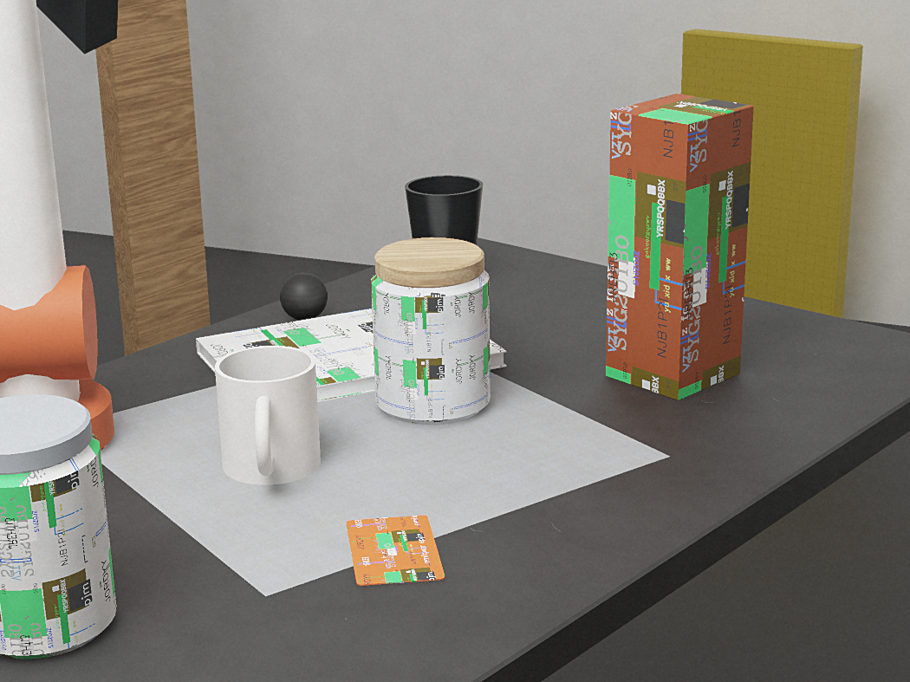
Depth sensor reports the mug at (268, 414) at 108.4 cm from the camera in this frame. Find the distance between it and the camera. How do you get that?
Depth: about 108.4 cm (given)
There's nothing to calculate: the depth is 108.4 cm.
